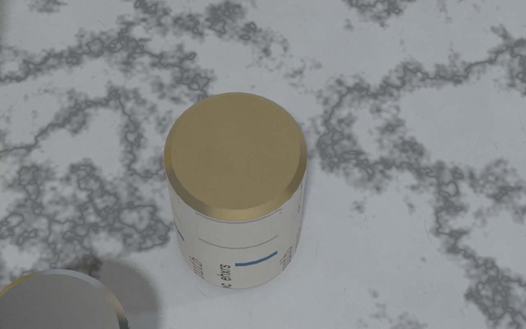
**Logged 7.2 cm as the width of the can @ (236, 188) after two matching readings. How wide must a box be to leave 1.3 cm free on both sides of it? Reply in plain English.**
Going by the figure you gave, it's 9.8 cm.

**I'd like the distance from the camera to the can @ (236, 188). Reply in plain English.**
The camera is 50.4 cm from the can @ (236, 188).

